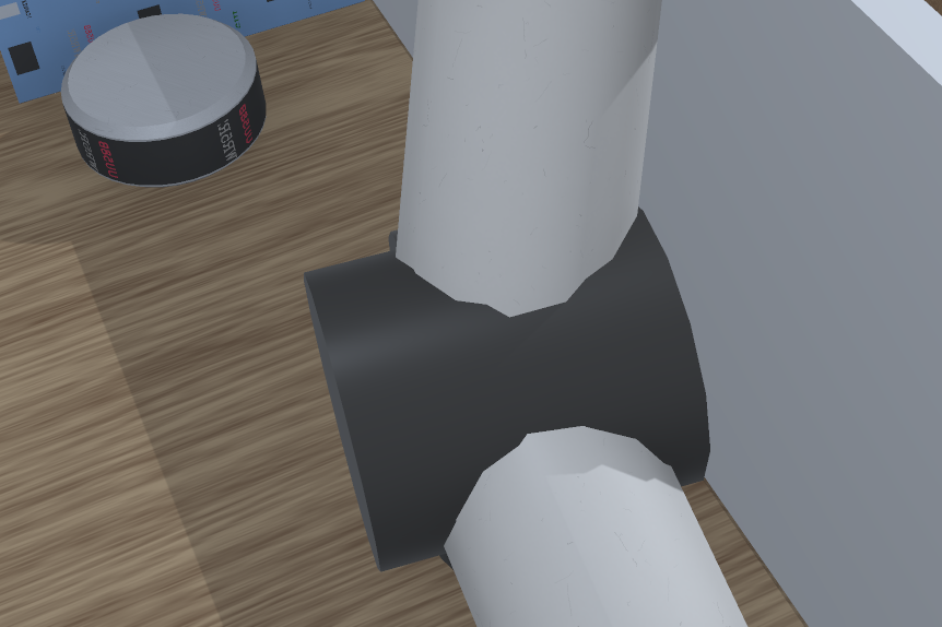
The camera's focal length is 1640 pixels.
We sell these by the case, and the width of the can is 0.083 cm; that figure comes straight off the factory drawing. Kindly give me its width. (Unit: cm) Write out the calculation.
0.083 cm can't be right, so I'll go by the picture.
Depth ≈ 70.4 cm
Endpoints: (69, 122), (261, 79)
Size in the image = √((261 - 69)² + (122 - 79)²) = 197 px
True size = depth × size in the image / focal length = 70.4 × 197 / 1640 = 8.5 cm
